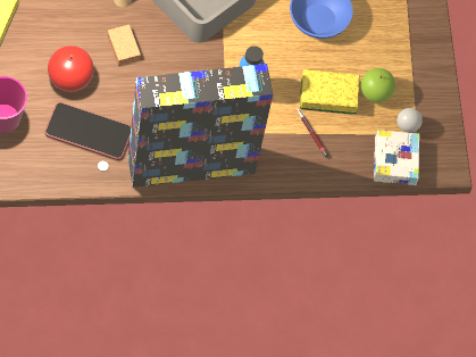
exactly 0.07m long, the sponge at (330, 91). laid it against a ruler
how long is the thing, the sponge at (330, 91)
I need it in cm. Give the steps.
Physical size = 7.0 cm, as given
There's nothing to calculate: the length is 7.0 cm.
